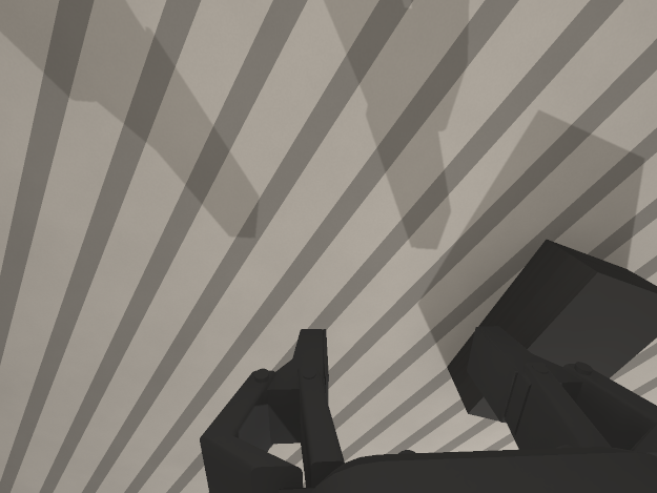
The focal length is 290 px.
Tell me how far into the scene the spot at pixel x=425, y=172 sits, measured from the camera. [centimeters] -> 11.8
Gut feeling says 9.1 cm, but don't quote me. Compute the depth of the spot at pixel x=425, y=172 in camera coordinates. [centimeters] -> 11.8
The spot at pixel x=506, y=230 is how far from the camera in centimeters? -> 13
